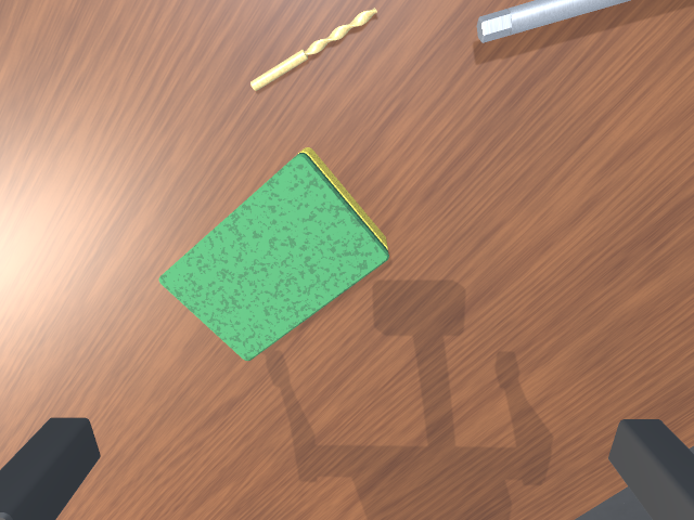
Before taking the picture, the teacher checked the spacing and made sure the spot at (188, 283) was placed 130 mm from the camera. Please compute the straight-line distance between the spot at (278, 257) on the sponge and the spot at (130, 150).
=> 62 mm.
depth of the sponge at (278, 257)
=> 125 mm.
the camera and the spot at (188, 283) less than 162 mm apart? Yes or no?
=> Yes.
